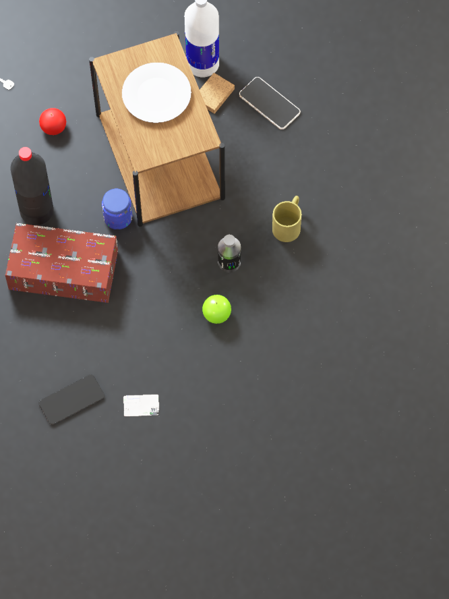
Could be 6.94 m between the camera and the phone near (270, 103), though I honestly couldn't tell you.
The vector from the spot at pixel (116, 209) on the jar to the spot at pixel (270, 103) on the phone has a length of 0.54 m.
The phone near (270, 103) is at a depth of 5.17 m.
